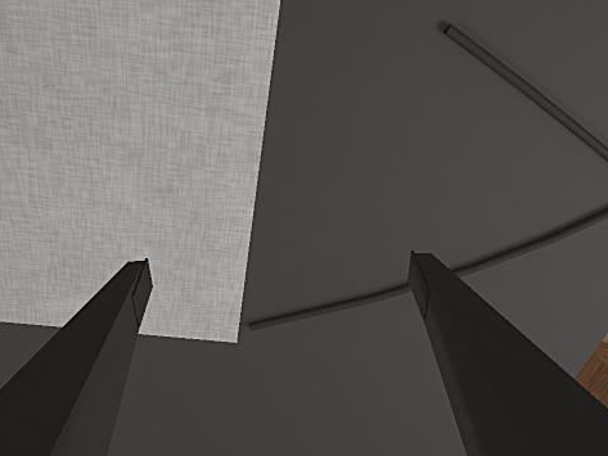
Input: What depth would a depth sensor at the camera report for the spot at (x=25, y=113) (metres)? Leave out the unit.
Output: 0.326
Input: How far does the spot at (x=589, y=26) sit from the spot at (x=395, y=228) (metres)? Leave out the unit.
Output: 0.174
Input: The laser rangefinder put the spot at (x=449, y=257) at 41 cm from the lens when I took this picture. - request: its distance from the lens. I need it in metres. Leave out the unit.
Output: 0.41
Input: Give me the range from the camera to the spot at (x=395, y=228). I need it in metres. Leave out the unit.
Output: 0.393
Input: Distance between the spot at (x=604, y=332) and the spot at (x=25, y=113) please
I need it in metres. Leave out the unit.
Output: 0.483
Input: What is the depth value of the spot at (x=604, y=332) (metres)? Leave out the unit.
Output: 0.46
